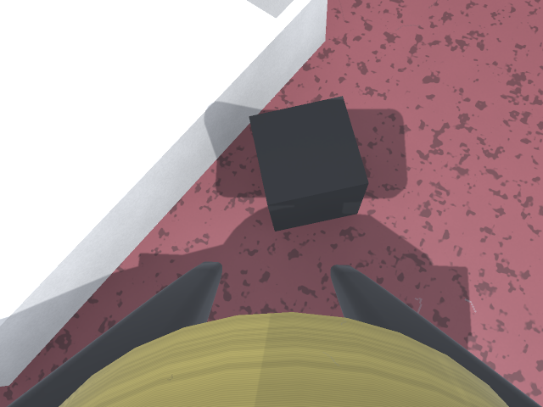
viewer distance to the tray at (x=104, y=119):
18.8 centimeters.
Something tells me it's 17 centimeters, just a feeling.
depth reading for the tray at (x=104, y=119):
18.8 centimeters.
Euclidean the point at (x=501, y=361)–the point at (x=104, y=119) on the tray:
18.2 centimeters.
